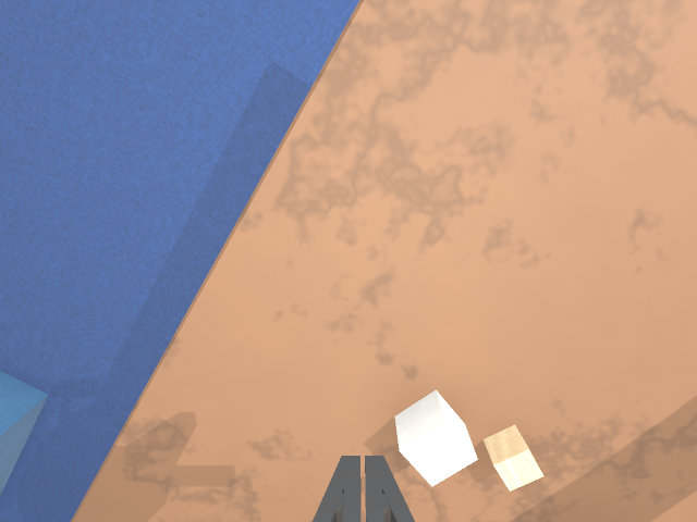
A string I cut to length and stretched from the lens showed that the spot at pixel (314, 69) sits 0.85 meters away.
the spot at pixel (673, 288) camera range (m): 0.2
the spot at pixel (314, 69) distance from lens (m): 0.85
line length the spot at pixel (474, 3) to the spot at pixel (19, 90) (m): 1.04
